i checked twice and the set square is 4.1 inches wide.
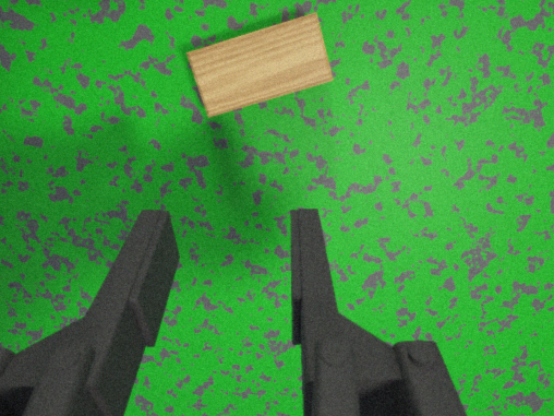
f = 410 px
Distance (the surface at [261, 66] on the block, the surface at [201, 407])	8.3 inches
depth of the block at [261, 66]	6.9 inches
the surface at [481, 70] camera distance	7.6 inches
